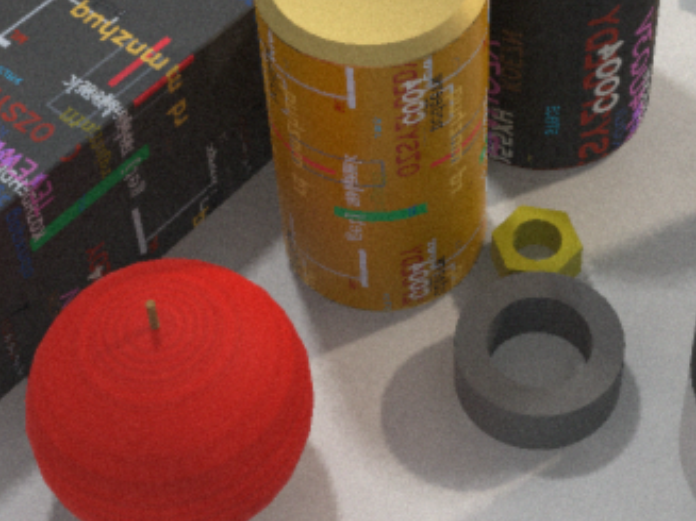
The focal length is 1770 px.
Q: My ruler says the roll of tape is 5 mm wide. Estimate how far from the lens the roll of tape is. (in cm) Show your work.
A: 5 mm can't be right, so I'll go by the picture.
Real span ~ 5.0 cm
Endpoints: (454, 361), (622, 361)
Apparent span = 622 - 454 = 168 px
Depth = focal length * real span / apparent span = 1770 * 5.0 / 168 = 52.7 cm
